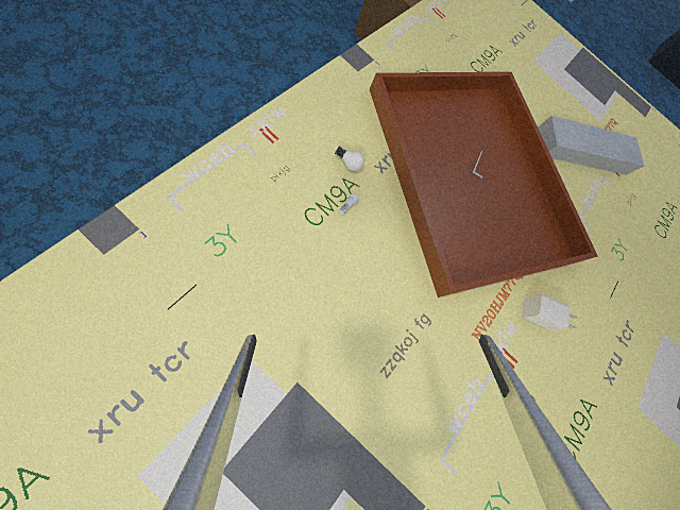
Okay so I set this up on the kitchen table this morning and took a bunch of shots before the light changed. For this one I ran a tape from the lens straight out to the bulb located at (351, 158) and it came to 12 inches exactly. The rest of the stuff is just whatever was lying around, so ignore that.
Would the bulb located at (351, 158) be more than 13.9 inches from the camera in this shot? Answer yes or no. No
